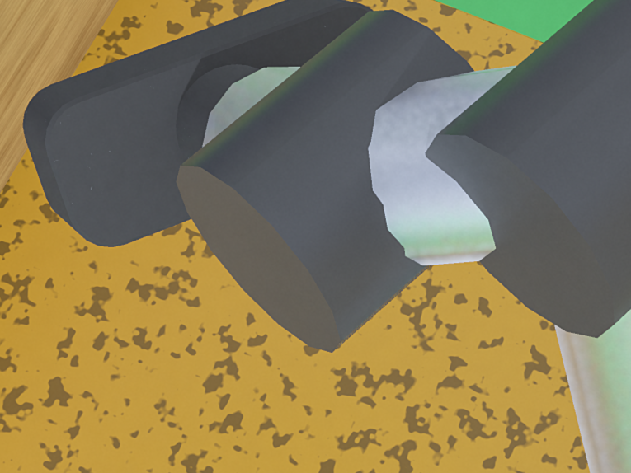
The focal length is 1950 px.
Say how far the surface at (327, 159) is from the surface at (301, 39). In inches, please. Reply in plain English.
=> The surface at (327, 159) and the surface at (301, 39) are 6.6 inches apart.
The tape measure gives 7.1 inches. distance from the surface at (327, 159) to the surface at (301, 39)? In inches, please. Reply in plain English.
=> The surface at (327, 159) and the surface at (301, 39) are 7.1 inches apart.
